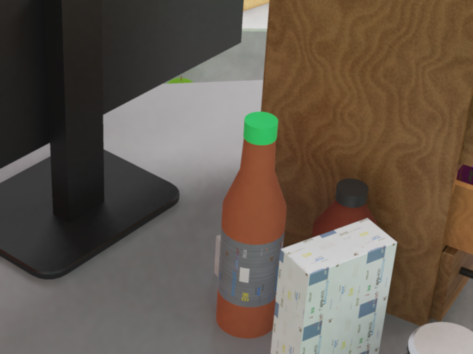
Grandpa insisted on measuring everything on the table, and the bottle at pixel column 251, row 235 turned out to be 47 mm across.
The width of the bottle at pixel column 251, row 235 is 47 mm.
